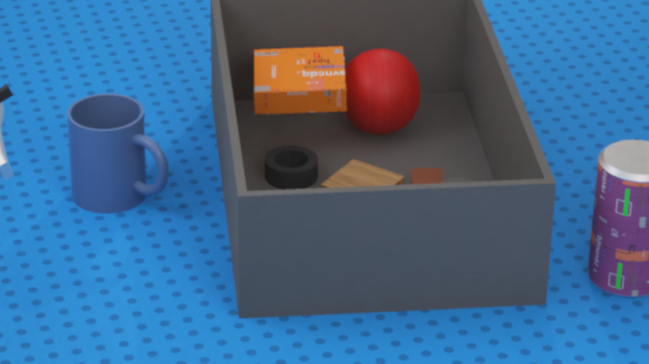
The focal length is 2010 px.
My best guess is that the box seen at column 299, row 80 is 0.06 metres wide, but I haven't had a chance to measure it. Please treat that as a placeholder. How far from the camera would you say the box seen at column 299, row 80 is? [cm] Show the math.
Physical size ~ 8.5 cm
Edge pixels: (254, 82), (345, 78)
Size in pixels = sqrt((345 - 254)**2 + (82 - 78)**2) = 91 px
Distance from the camera = focal length * physical size / size in pixels = 2010 * 8.5 / 91 = 187.7 cm
